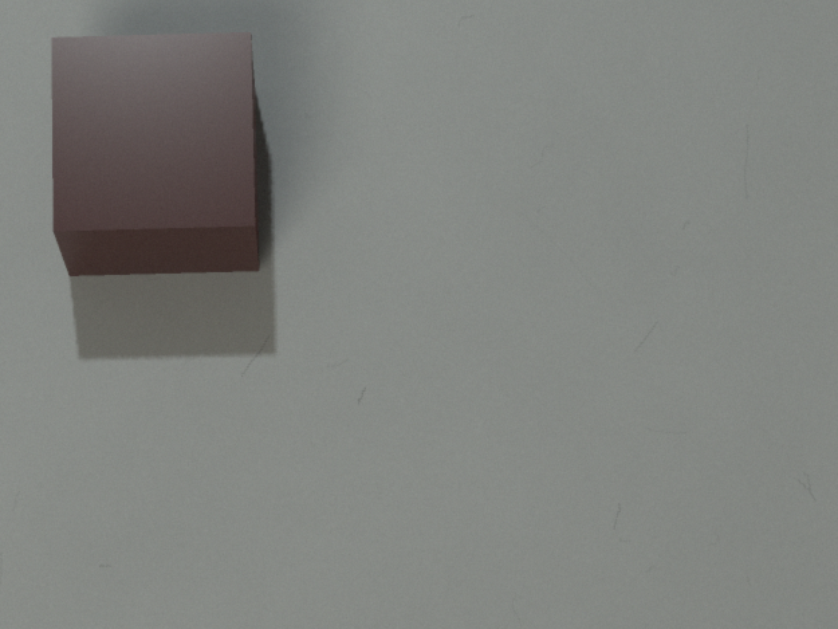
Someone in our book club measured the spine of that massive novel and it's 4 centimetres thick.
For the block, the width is 3.6 centimetres.
